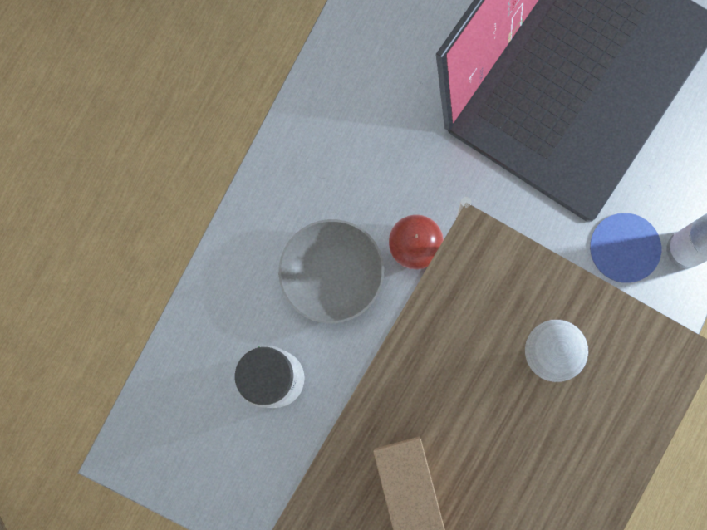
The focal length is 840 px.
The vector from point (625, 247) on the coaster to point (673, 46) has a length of 11.3 inches.
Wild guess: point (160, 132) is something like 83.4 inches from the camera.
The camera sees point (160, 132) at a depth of 80 inches.
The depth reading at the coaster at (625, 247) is 43.1 inches.
